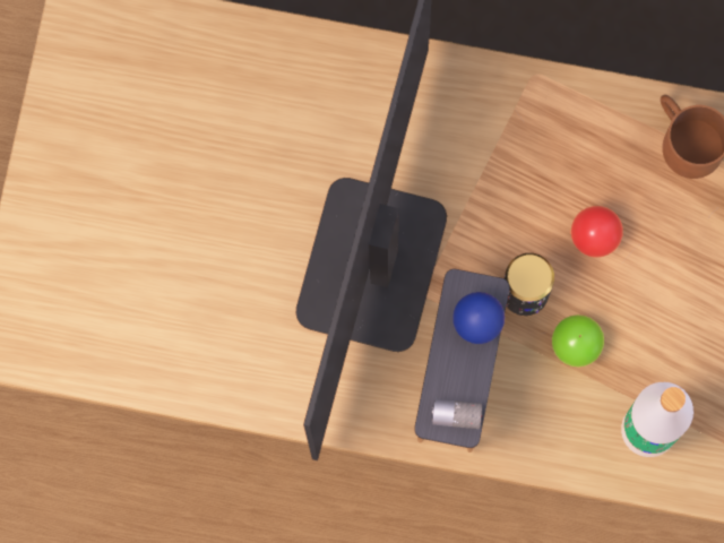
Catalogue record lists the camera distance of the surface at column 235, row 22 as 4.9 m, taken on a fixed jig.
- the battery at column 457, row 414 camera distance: 4.43 m.
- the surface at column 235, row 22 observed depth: 4.9 m.
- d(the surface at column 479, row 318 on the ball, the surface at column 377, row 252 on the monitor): 0.22 m.
